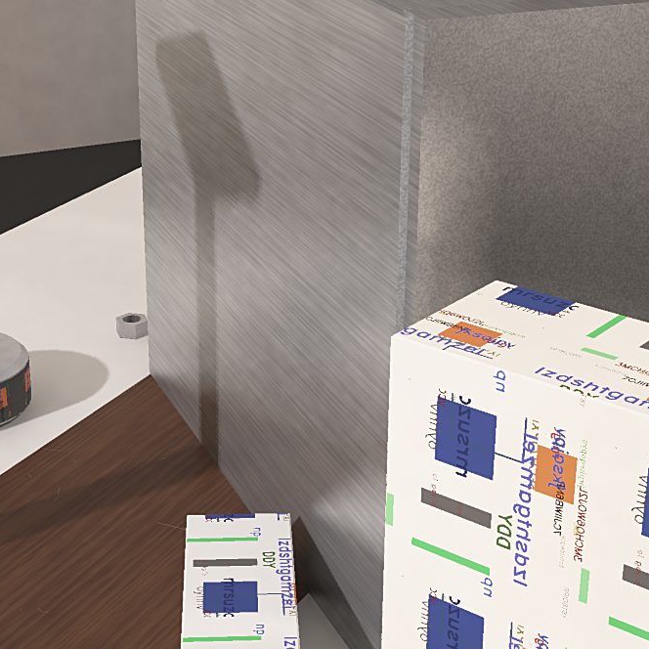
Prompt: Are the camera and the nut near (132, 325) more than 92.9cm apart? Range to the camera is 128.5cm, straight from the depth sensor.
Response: yes

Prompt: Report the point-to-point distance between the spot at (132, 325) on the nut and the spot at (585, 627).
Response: around 70.3cm

